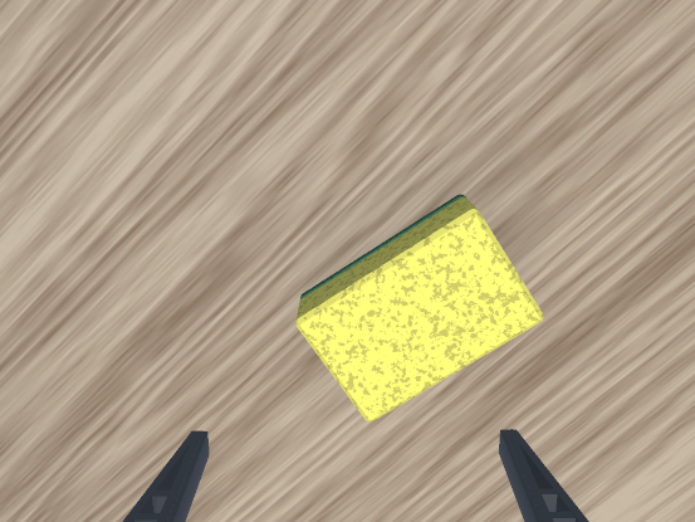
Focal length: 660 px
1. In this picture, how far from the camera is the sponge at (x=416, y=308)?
10.3 in.
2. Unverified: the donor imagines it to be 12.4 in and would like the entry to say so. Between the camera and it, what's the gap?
Looks like 10.3 in.
